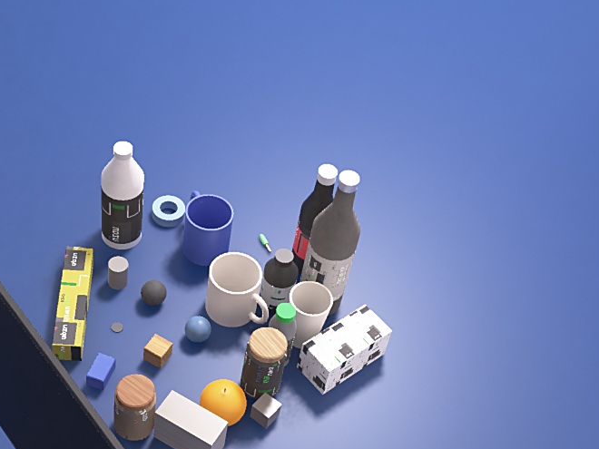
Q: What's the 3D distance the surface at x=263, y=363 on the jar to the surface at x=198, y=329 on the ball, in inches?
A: 6.1 inches.
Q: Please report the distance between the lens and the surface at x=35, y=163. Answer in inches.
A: 76.7 inches.
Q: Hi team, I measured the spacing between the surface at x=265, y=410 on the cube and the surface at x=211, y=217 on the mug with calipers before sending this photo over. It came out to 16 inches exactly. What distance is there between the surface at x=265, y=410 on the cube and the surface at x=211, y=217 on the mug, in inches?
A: 16 inches.
